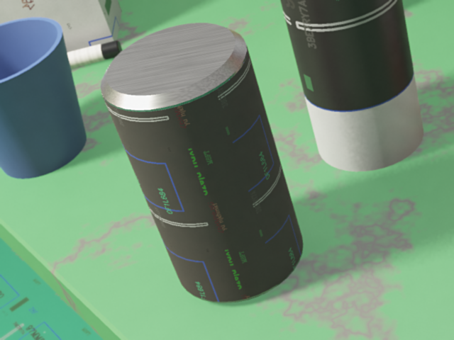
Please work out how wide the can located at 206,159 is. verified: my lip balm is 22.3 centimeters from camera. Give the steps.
Distance: about 39.8 cm
Edges: (141, 191), (272, 136)
Apparent size = sqrt((272 - 141)^2 + (191 - 136)^2) = 142 px
Focal length: about 880 px
True size = distance * apparent size / focal length = 39.8 * 142 / 880 = 6.4 cm
